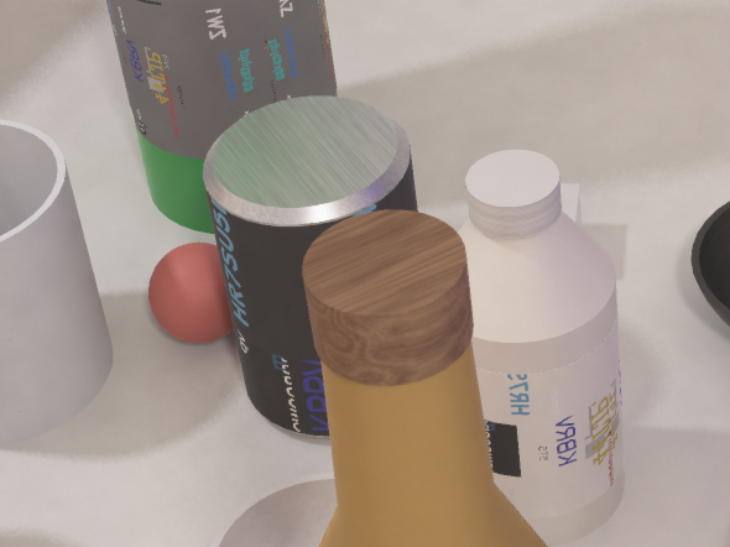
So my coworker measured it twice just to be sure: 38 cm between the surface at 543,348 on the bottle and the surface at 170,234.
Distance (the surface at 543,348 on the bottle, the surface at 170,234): 38 cm
